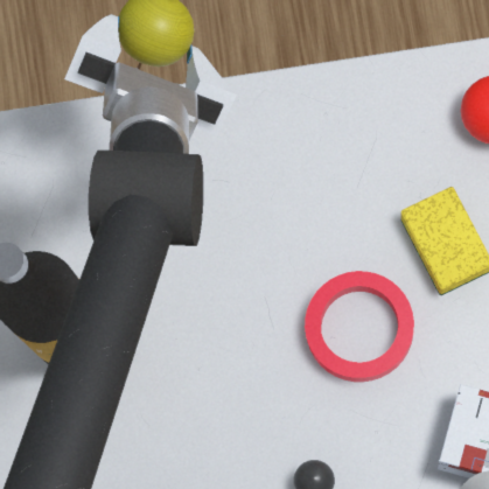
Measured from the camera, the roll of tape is 1.61 meters away.
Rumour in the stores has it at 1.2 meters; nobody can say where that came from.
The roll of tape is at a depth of 1.61 meters.
